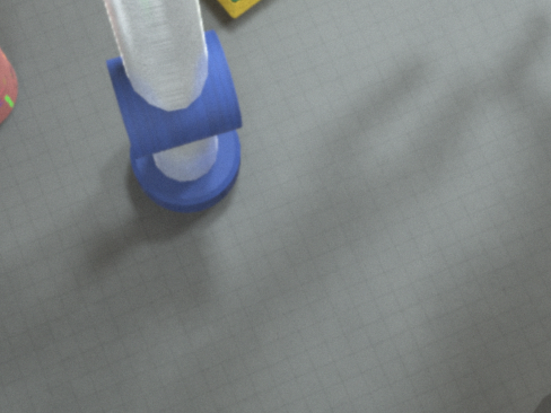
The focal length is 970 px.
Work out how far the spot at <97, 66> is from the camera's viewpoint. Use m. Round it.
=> 0.78 meters
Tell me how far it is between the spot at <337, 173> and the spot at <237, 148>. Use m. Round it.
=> 0.09 meters
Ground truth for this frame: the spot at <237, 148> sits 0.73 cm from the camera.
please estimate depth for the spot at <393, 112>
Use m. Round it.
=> 0.78 meters
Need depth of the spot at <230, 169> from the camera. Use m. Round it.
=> 0.73 meters
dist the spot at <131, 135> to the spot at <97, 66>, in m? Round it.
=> 0.22 meters
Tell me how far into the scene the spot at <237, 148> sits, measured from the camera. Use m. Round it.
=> Roughly 0.73 meters. The 0.73 cm figure must have the wrong number or unit.
